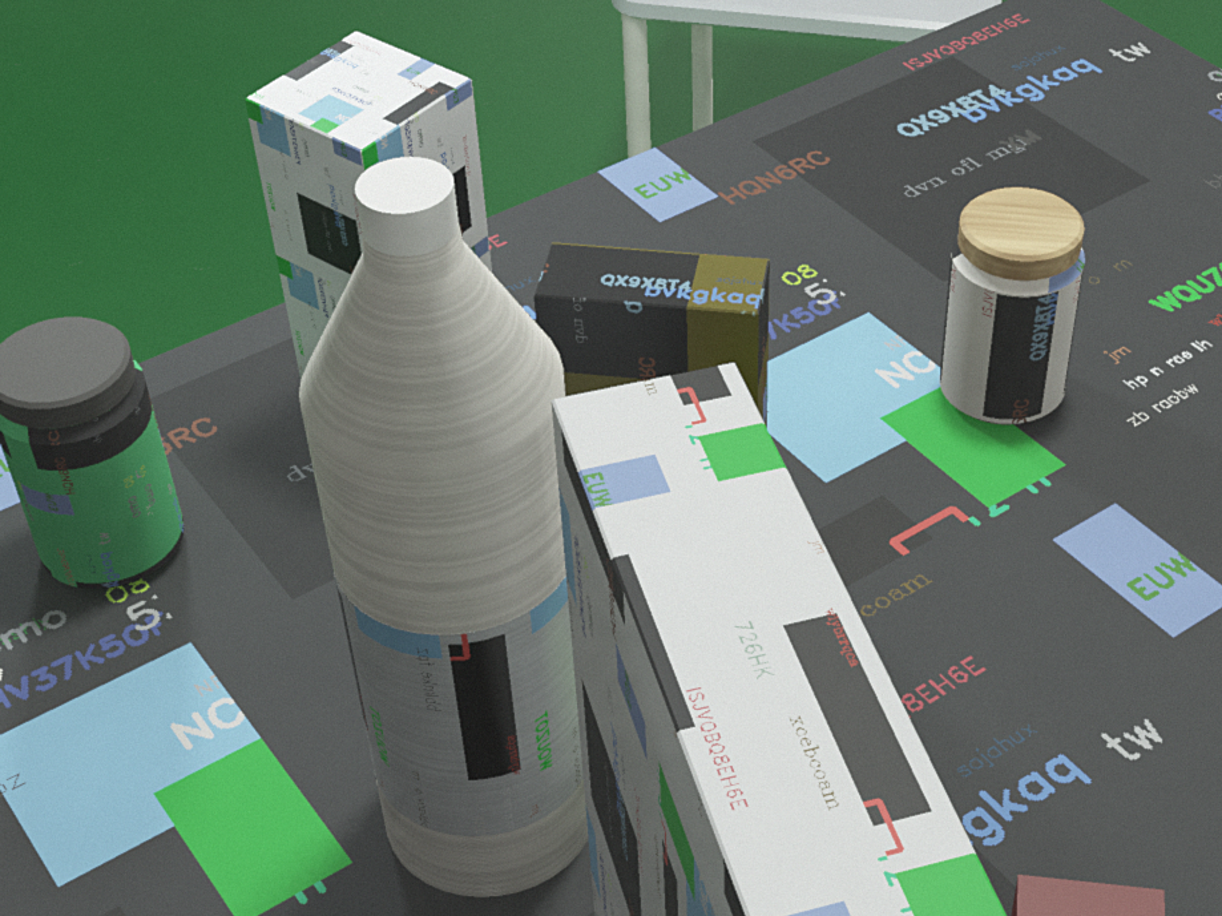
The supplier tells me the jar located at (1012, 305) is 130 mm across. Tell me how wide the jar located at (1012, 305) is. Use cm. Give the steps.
Real size ≈ 13.0 cm (given)
So the width is 13.0 cm.
